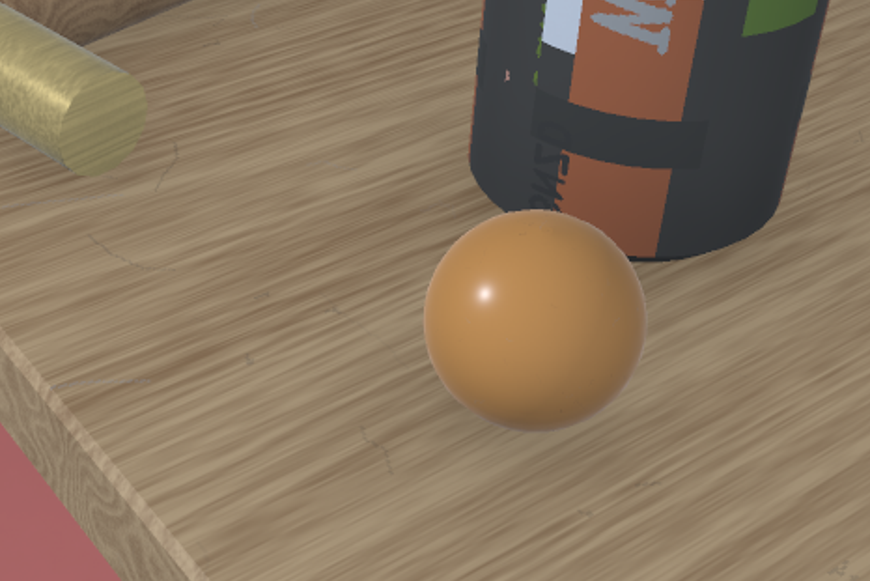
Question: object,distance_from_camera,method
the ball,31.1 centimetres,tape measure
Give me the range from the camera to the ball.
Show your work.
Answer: Depth ≈ 31.1 cm (given)
Answer: 31.1 cm
